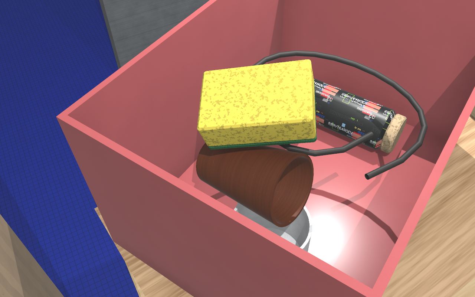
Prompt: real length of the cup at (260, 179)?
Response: 10.4cm.

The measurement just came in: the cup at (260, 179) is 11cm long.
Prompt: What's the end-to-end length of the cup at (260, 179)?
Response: 11cm.

